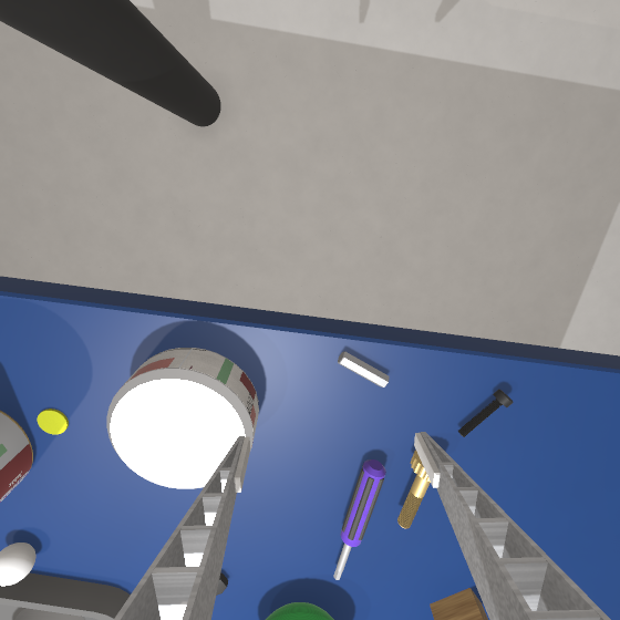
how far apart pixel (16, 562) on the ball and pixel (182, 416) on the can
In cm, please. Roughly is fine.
20 centimeters or so.
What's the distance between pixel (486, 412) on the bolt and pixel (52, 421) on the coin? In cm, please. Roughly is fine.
Roughly 29 centimeters in a straight line.
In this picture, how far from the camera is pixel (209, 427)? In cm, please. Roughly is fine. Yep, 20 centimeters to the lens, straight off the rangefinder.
That's given as 20 centimeters.
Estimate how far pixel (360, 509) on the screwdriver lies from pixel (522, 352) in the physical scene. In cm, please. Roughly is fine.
15 centimeters
